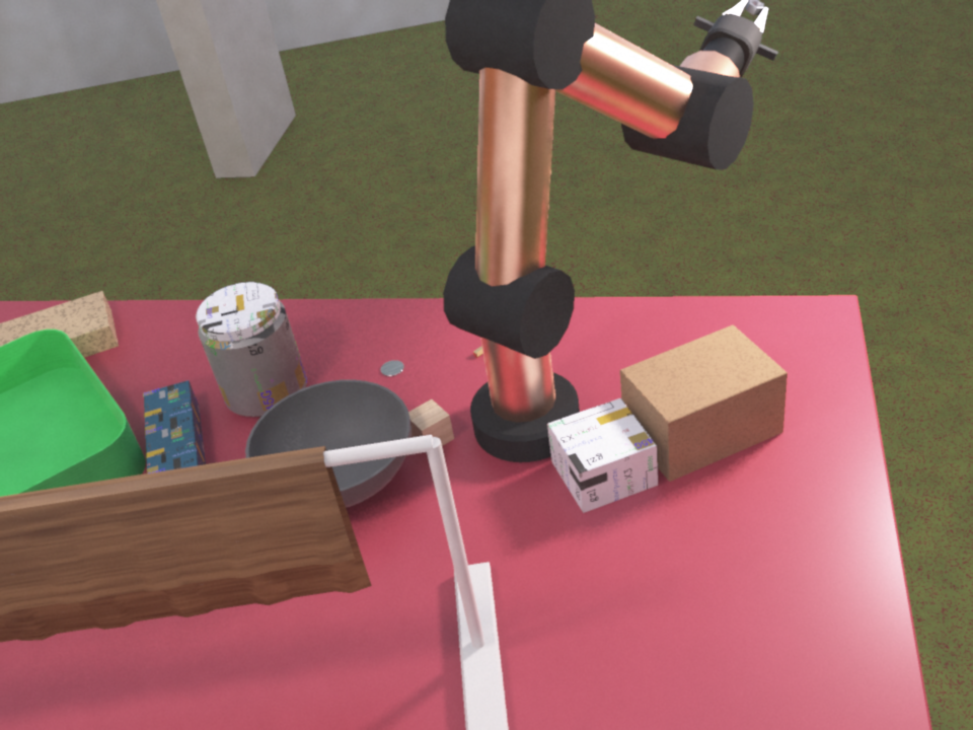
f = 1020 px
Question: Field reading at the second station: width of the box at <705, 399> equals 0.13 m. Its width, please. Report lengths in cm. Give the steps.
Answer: True size ~ 13.0 cm (from the question)
There's nothing to calculate: the width is 13.0 cm.
